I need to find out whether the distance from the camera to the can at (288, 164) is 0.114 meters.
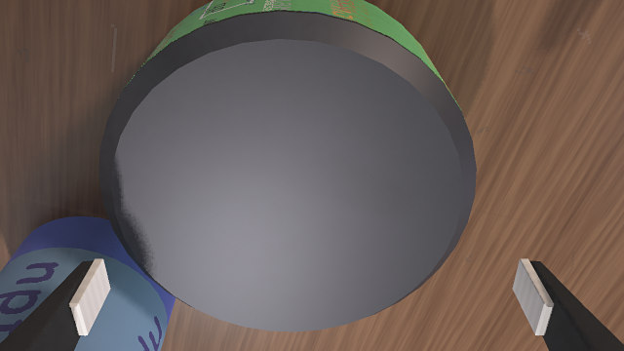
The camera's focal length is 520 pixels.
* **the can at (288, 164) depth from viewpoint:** 0.109 meters
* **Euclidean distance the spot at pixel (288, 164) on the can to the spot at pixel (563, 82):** 0.08 meters
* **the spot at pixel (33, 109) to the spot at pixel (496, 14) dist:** 0.123 meters
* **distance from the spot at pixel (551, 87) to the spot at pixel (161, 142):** 0.101 meters
